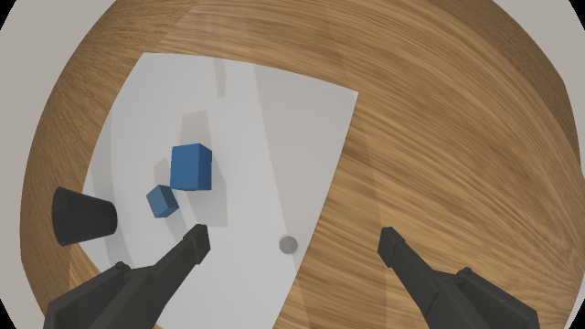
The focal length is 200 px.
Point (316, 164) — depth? 21.9 cm.
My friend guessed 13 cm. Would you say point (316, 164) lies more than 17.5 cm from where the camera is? Yes.
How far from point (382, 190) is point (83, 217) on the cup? 37.7 cm.
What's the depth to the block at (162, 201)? 19.6 cm.
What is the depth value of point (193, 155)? 19.6 cm.
